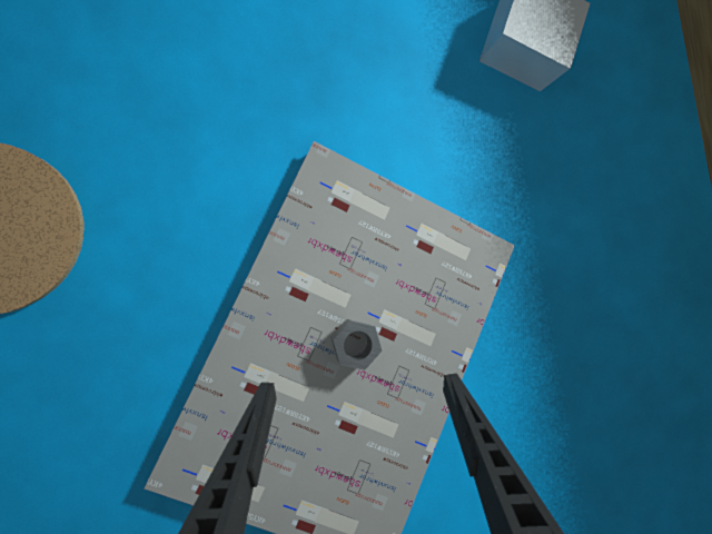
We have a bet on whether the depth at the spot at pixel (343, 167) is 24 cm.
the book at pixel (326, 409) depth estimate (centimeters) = 22.2
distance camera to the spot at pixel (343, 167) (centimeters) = 23.2
